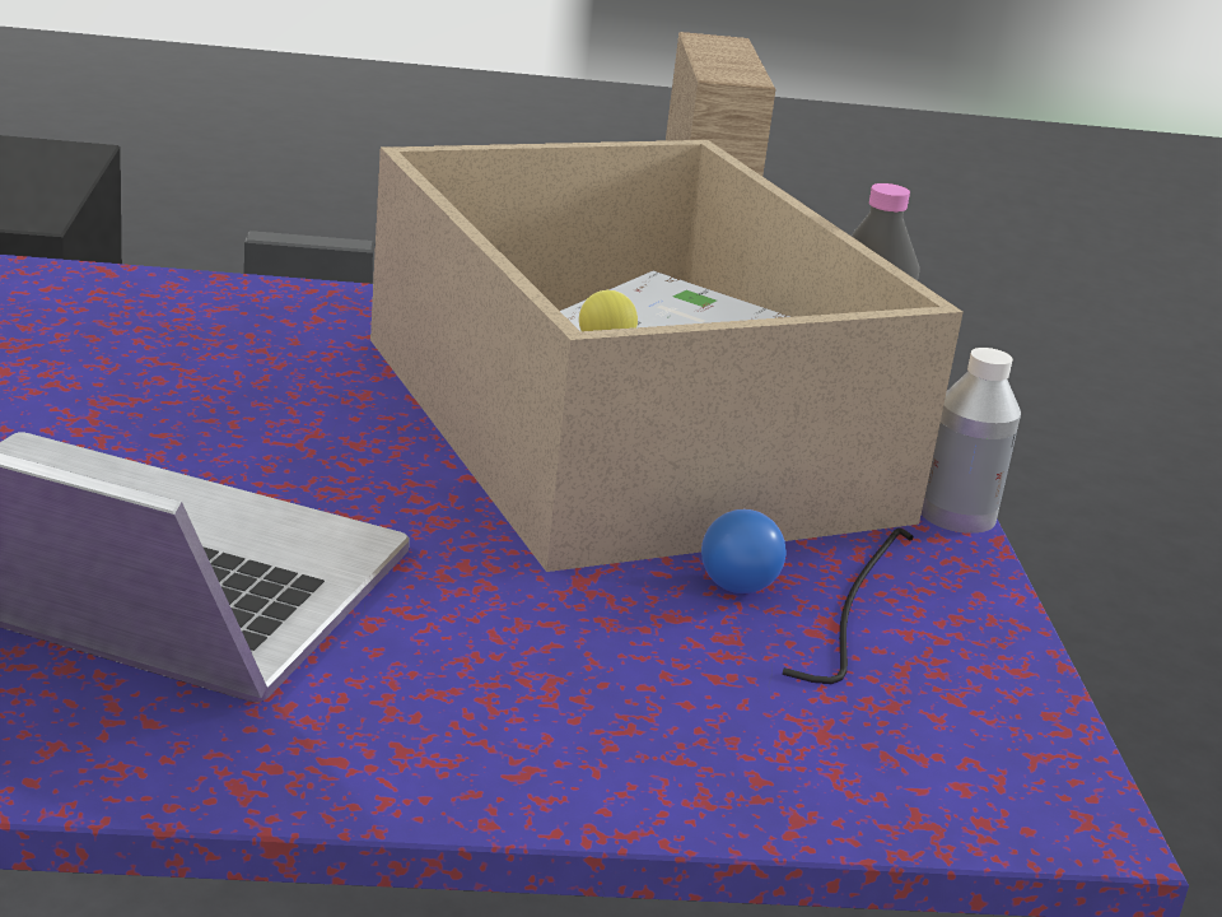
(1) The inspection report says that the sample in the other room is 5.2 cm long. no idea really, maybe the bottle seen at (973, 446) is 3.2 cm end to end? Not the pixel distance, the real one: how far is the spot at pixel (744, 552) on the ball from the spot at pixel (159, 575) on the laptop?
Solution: approx. 40.1 cm
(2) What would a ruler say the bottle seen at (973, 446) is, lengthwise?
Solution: approx. 13.8 cm
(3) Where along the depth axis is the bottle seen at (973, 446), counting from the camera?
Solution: approx. 129.8 cm
